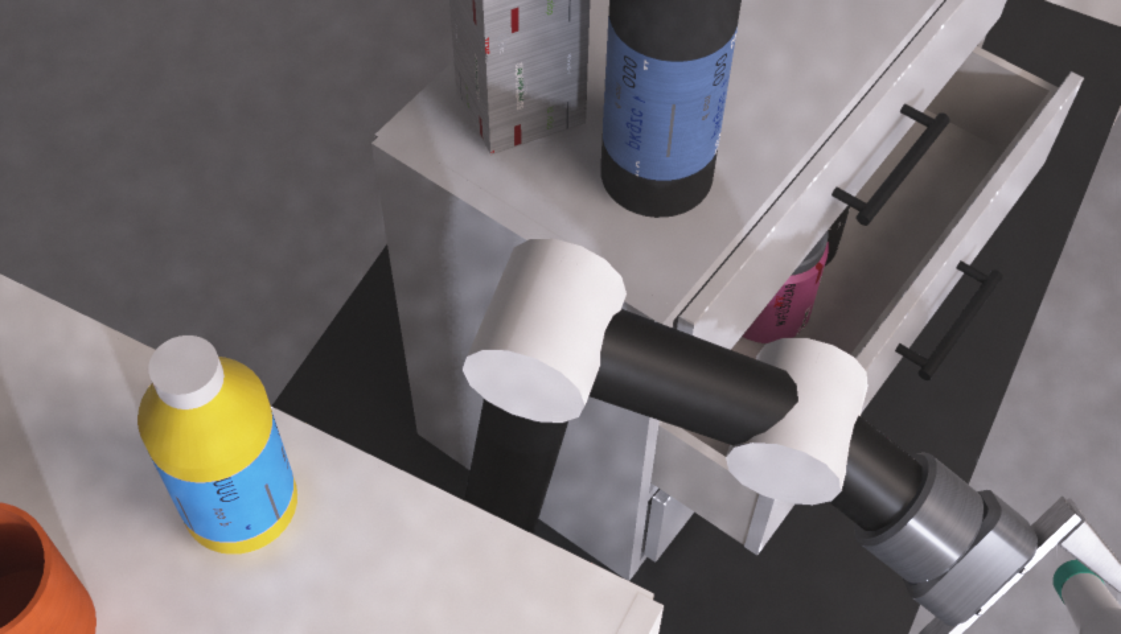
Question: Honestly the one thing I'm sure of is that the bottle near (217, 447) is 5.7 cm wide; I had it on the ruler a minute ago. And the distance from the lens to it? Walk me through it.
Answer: True span: about 5.7 cm (given)
Opposite edges: (158, 472), (273, 415)
Span in pixels = sqrt((273 - 158)^2 + (472 - 415)^2) = 128 px
Focal length: about 1450 px
Distance from the camera = focal length * true span / span in pixels = 1450 * 5.7 / 128 = 64.6 cm
